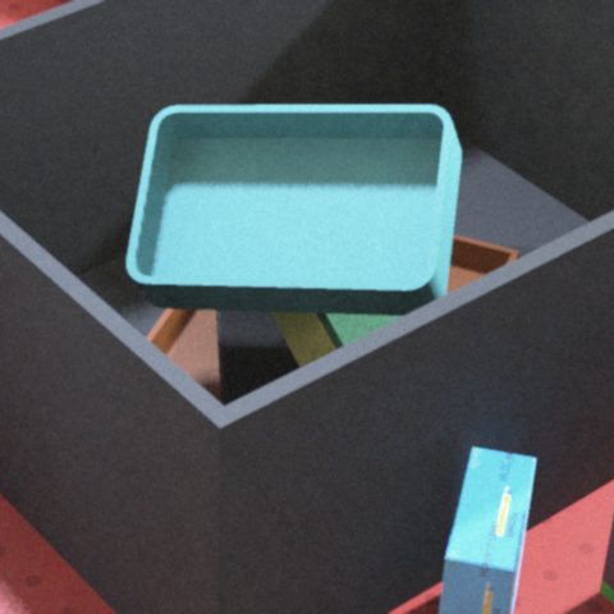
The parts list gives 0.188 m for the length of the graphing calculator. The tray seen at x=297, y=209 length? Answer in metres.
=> 0.15
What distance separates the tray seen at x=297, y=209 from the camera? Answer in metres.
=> 0.975
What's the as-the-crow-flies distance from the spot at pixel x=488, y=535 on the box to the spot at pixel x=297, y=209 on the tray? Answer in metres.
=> 0.199
